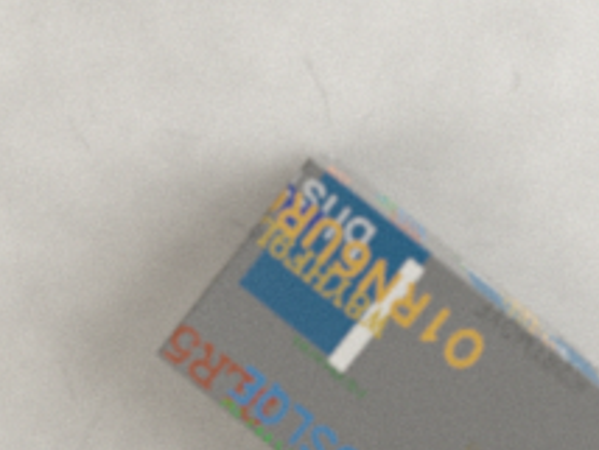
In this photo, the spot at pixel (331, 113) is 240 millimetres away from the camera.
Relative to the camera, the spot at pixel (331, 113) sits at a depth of 240 millimetres.
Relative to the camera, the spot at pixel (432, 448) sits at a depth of 202 millimetres.
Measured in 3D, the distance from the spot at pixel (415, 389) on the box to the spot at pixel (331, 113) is 76 millimetres.
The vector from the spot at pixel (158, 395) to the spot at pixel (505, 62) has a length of 124 millimetres.
